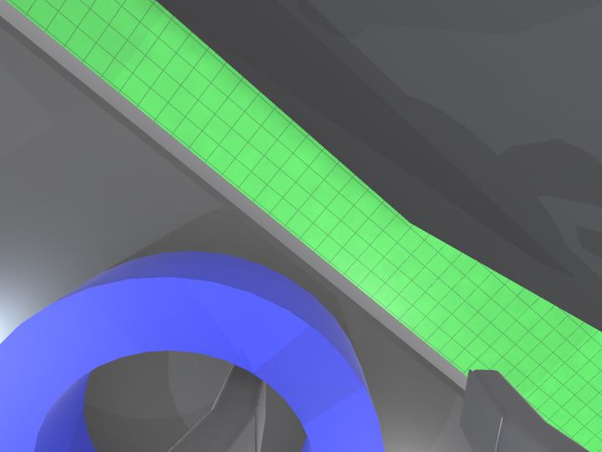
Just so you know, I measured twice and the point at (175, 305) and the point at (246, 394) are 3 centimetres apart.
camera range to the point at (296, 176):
77 centimetres
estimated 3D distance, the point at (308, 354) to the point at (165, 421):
7 centimetres
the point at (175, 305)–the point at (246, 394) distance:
3 centimetres
